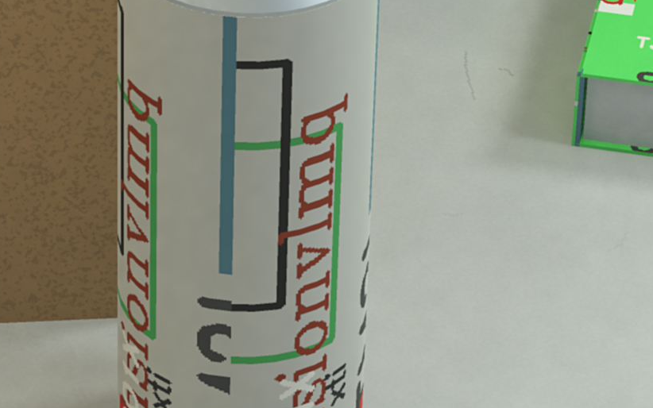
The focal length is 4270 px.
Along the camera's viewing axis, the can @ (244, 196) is 86.3 cm out.
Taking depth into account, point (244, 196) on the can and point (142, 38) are 3.9 cm apart.
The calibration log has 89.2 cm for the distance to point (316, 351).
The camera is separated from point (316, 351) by 89.2 cm.
